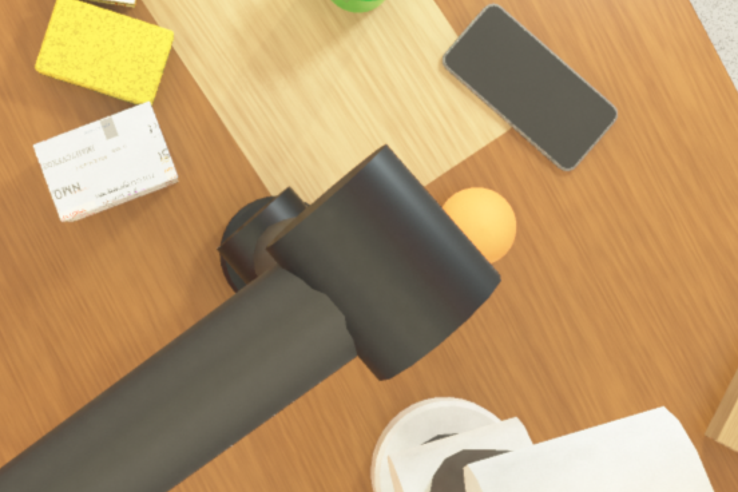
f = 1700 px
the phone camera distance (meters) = 1.48
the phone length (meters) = 0.15
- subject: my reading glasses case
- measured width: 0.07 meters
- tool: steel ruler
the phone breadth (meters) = 0.07
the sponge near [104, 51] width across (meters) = 0.07
